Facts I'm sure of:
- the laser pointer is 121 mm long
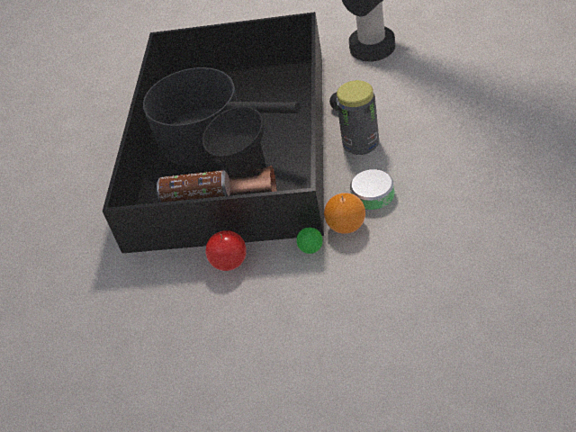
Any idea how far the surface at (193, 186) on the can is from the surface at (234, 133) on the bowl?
About 170 mm.

